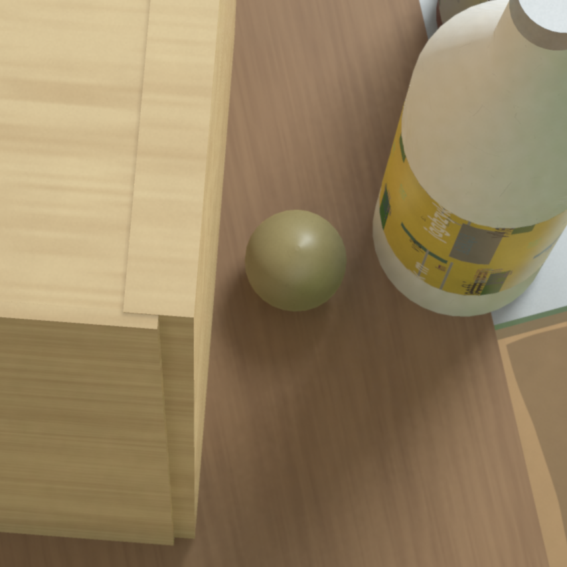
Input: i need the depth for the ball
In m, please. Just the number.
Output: 0.991
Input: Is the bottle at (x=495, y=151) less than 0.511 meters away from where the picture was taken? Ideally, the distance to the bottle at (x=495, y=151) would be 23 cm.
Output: No
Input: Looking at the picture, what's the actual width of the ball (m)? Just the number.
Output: 0.042
